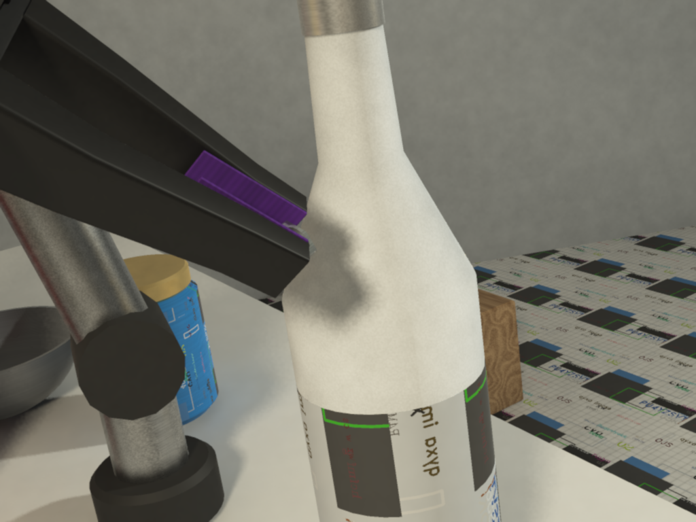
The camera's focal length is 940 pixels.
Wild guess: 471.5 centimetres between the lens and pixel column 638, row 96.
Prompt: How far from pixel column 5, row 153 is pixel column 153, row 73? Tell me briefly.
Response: About 287.1 centimetres.

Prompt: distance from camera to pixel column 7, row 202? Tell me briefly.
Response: Estimated at 48.4 centimetres.

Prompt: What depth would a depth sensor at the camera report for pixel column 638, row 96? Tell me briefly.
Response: Approximately 318.6 centimetres.

